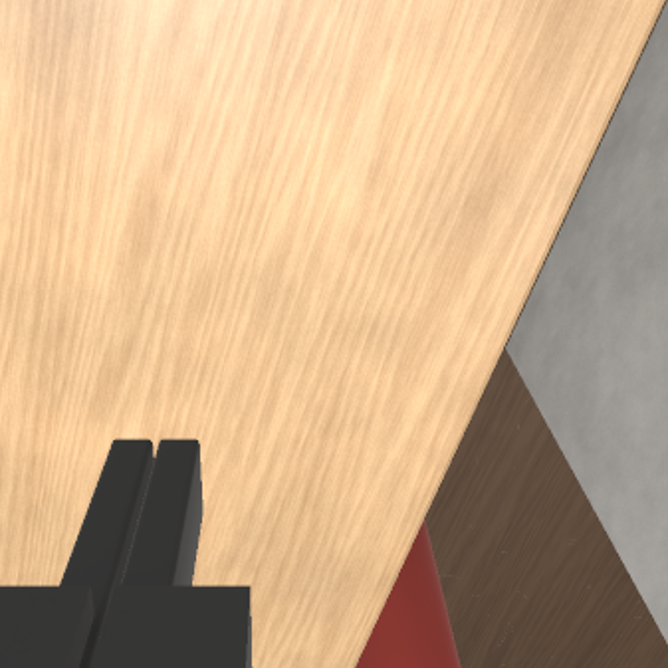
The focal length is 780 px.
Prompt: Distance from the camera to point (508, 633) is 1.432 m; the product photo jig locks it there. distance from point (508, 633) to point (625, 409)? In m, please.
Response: 0.769

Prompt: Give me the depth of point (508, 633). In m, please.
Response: 1.432

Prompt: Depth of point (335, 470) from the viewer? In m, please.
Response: 0.273

